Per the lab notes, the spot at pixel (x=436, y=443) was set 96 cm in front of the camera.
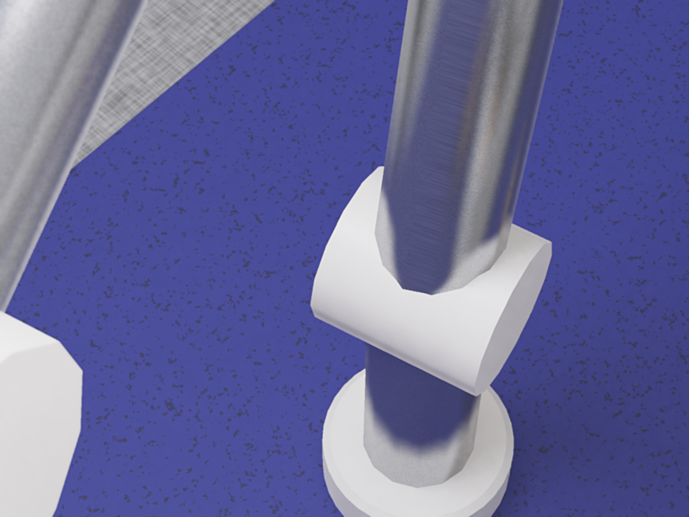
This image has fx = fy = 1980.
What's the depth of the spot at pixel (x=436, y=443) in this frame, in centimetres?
96 cm
